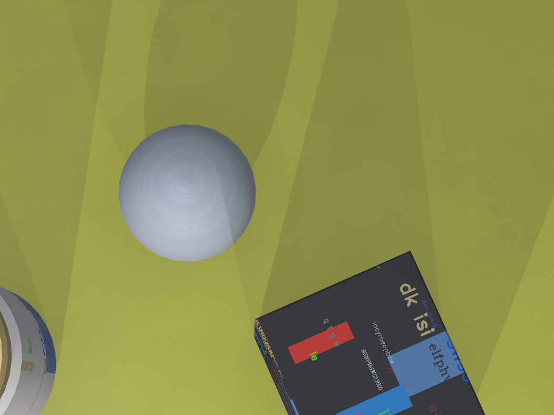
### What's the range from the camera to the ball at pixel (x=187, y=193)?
742 mm

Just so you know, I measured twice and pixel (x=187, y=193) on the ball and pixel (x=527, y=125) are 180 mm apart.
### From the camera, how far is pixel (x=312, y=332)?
611 mm

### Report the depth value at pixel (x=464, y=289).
770 mm

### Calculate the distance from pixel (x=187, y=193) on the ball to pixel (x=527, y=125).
180 mm

